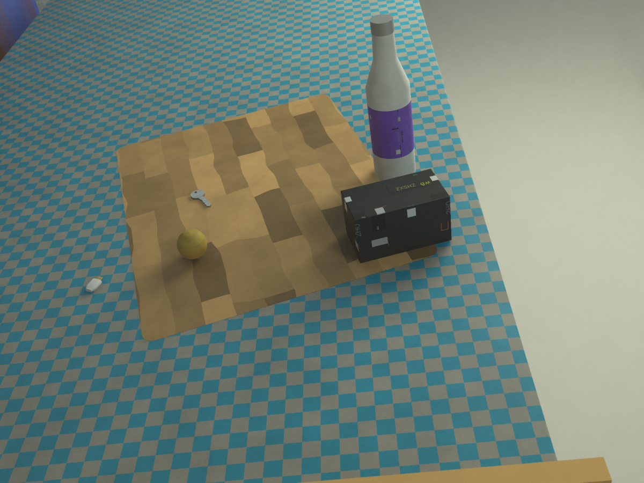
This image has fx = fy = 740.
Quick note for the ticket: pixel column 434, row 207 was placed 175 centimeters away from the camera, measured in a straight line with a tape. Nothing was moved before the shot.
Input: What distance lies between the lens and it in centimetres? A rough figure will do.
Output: 175 centimeters
